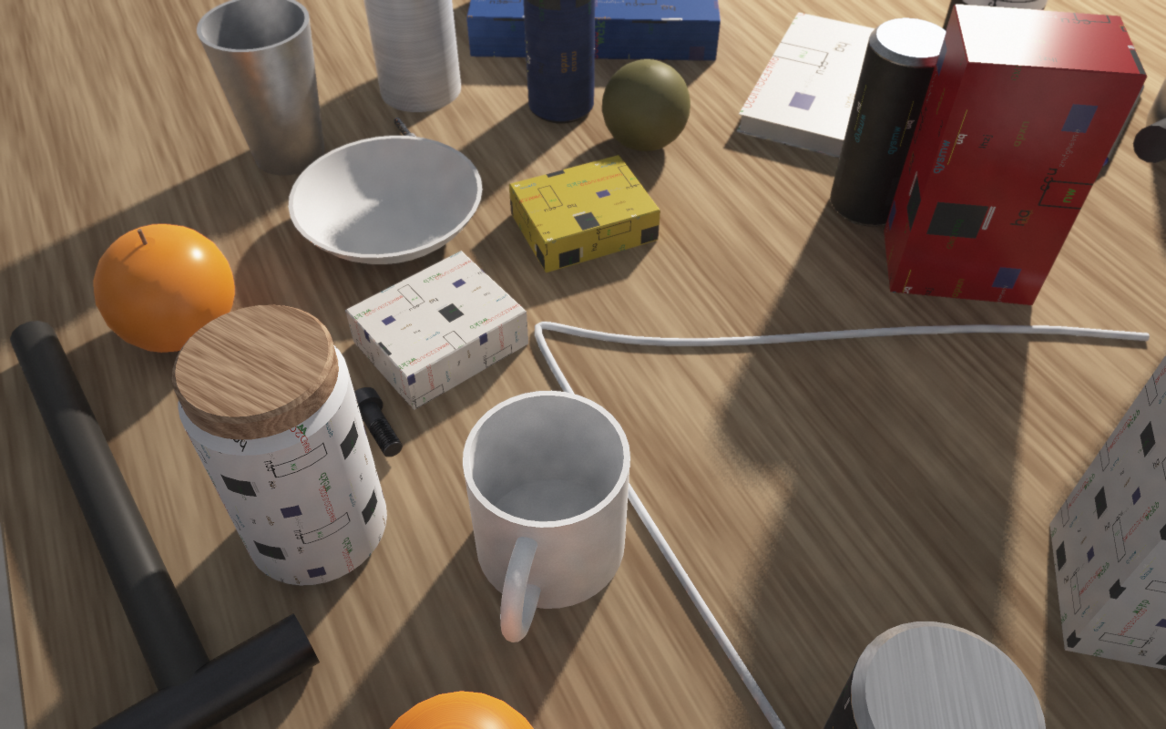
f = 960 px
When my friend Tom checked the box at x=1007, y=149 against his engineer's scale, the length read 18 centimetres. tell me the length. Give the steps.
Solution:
Real size = 18.0 cm (from the question)
Answer: 18.0 cm
